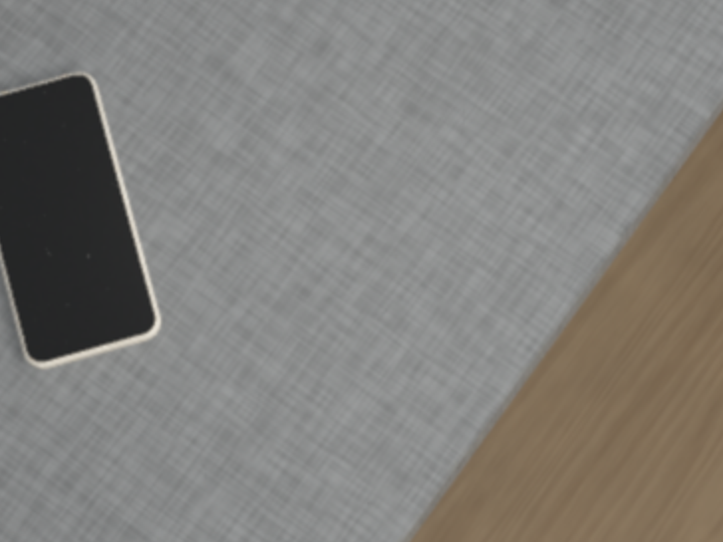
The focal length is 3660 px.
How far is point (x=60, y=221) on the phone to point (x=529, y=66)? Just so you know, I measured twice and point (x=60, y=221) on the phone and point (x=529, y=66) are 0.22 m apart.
0.22 m

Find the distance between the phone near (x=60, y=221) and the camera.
1.62 m

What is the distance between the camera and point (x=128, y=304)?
1.61 m

